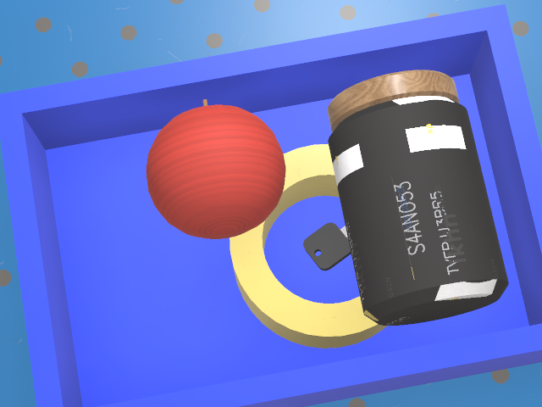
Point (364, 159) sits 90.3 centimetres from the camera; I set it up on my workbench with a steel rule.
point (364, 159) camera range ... 90.3 centimetres
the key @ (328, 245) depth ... 98.7 centimetres
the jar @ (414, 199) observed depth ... 88.2 centimetres
